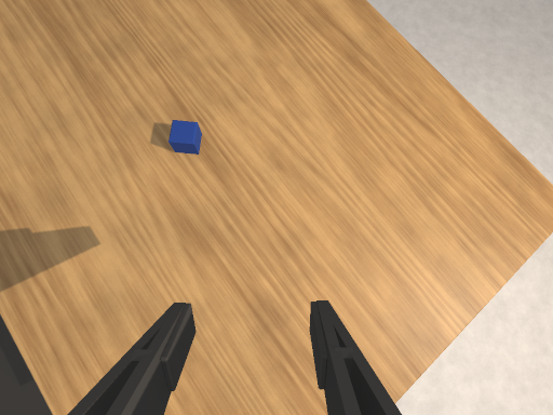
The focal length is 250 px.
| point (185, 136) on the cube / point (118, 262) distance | 5.1 inches. |
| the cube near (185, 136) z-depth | 9.2 inches. |
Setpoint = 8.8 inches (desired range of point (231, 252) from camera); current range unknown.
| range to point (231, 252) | 9.2 inches. |
